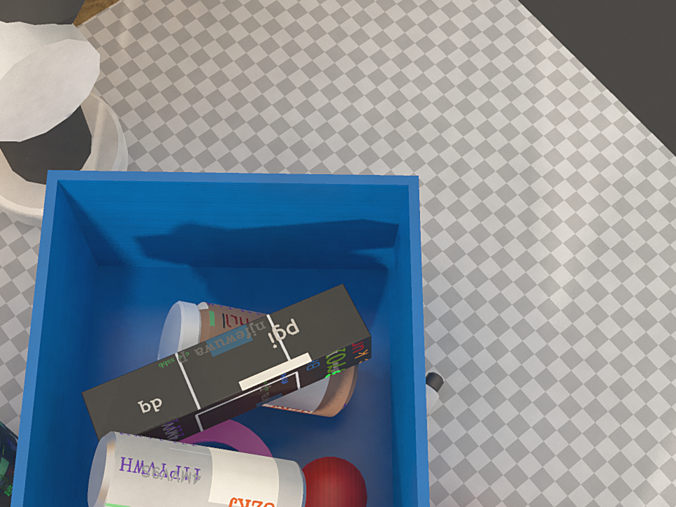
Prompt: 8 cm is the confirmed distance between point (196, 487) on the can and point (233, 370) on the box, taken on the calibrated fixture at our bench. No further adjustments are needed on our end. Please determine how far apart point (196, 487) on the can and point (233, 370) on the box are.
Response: 8 cm

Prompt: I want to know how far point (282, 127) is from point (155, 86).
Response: 11 cm

